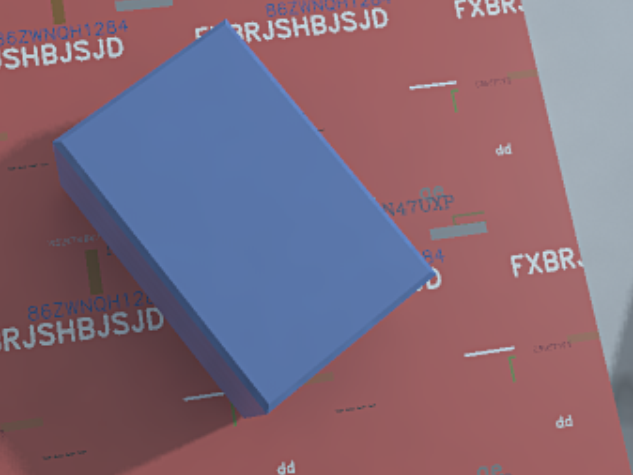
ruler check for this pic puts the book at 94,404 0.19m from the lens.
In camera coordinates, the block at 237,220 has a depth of 0.171m.
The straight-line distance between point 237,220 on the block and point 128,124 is 0.026m.
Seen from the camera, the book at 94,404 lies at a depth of 0.19m.
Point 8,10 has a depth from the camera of 0.203m.
